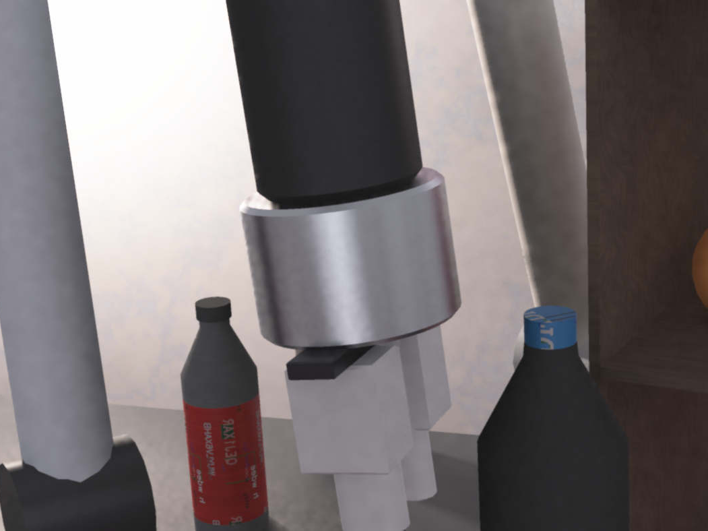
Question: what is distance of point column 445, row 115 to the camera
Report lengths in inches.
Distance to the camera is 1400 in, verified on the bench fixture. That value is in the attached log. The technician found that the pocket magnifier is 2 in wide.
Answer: Roughly 66.9 in. The 1400 in figure must have the wrong number or unit.

